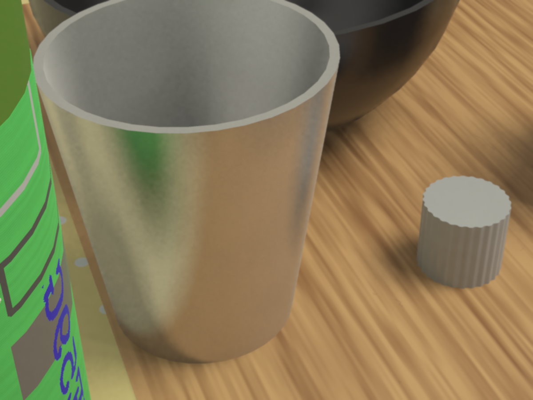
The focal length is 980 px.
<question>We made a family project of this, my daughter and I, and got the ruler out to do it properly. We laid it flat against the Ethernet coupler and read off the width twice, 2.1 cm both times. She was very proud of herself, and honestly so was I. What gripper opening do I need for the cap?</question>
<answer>3 cm</answer>
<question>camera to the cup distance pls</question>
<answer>27.1 cm</answer>
